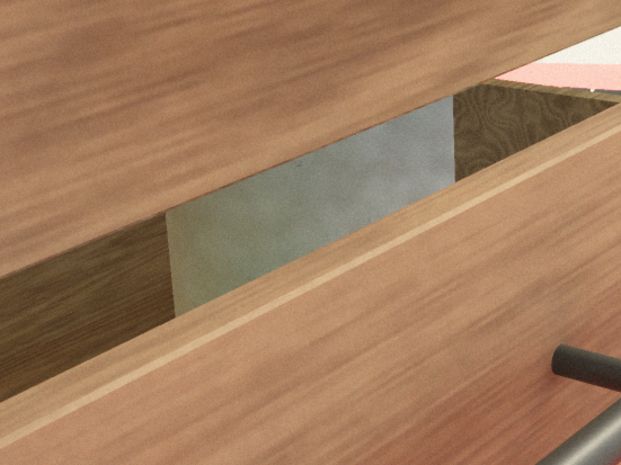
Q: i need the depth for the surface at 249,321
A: 0.268 m
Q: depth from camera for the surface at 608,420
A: 0.321 m
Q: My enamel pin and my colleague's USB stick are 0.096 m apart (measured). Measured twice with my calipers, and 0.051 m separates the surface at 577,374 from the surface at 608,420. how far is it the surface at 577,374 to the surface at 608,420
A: 0.051 m
